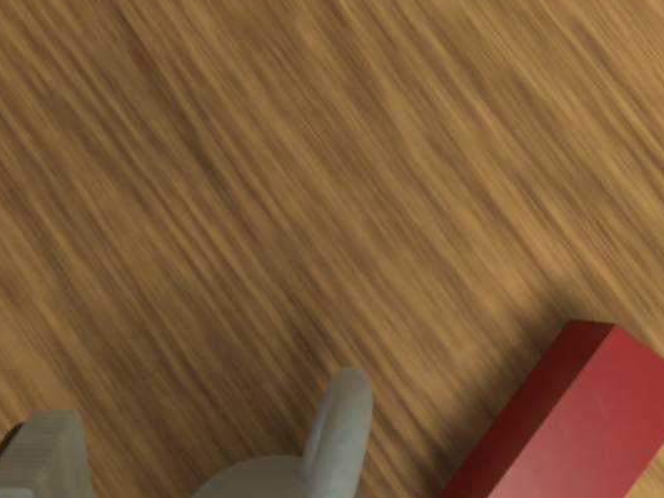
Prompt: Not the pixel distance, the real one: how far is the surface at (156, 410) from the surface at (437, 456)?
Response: They're about 91 millimetres apart.

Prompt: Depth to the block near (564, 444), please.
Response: Looks like 183 millimetres.

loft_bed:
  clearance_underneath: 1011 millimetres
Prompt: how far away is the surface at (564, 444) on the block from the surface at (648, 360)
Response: Estimated: 32 millimetres.

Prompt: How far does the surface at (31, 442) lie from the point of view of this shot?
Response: 97 millimetres, roughly.

